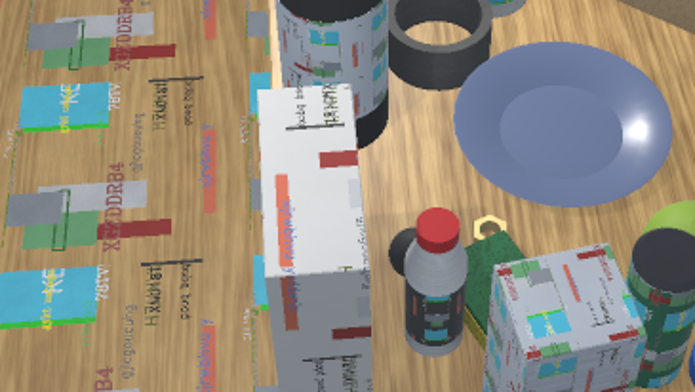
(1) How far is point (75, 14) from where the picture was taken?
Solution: Around 2.17 m.
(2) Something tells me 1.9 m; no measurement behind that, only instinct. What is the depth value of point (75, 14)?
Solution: Around 2.17 m.
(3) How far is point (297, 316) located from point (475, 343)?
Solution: Around 0.225 m.
